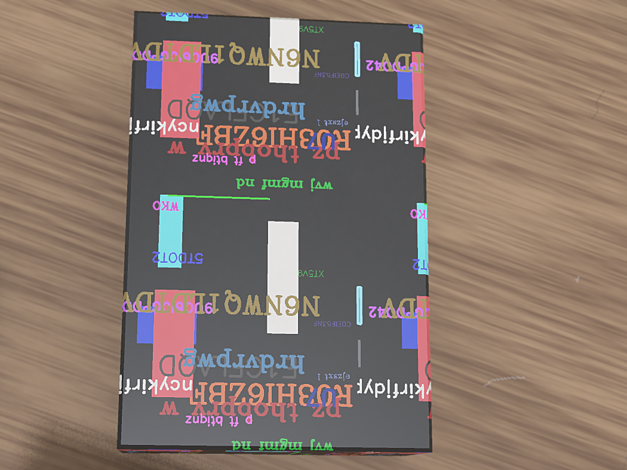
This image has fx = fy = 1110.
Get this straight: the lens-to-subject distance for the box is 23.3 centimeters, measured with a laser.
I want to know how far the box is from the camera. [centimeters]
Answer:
23.3 centimeters
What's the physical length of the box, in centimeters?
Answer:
9.4 centimeters
